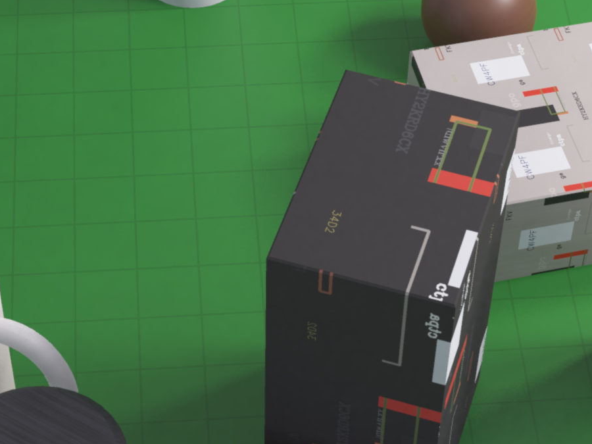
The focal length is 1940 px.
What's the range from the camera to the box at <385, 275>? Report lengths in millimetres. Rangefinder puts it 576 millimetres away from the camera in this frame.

576

